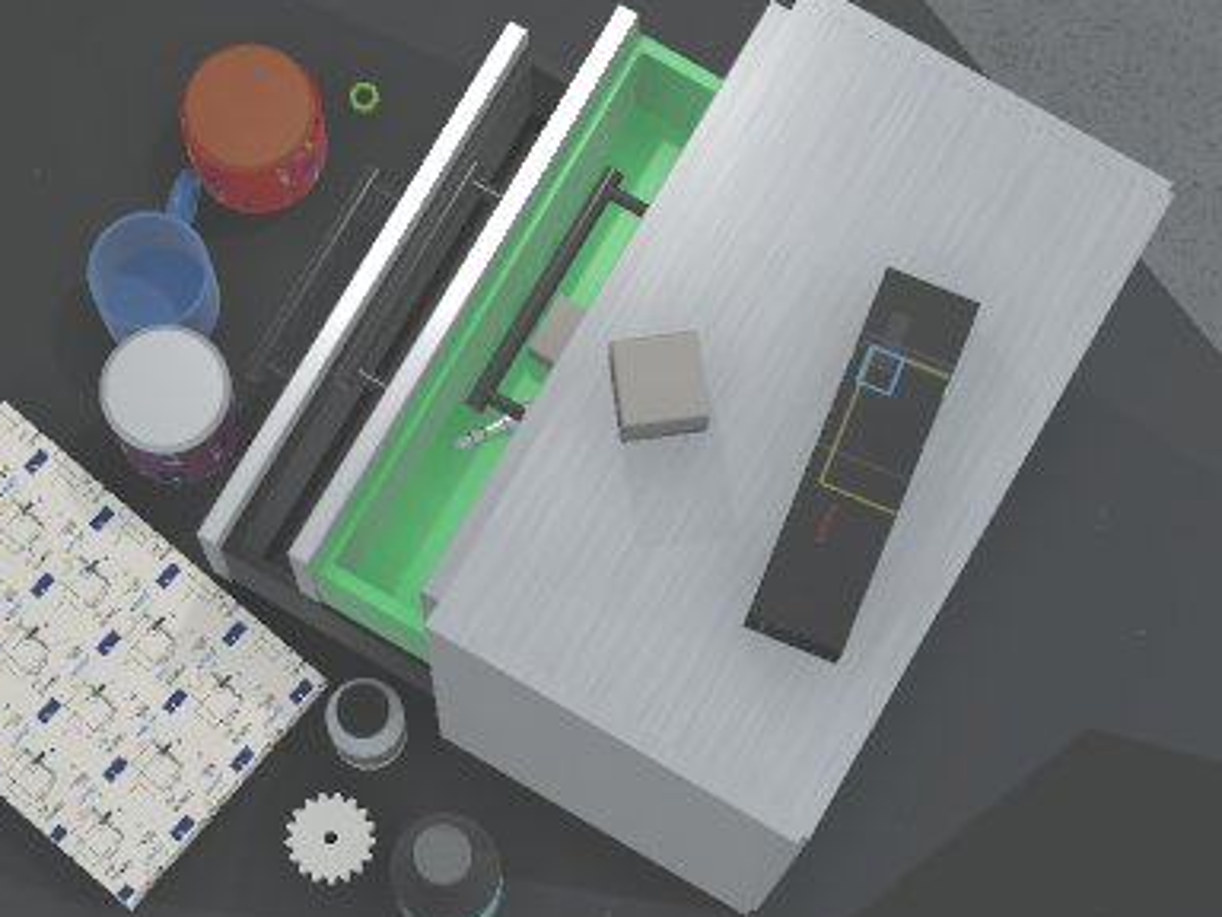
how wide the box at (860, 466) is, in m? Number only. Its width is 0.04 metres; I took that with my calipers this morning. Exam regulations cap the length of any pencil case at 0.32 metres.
0.04
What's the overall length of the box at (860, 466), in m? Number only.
0.16
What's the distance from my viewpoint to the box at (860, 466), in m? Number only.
1.67
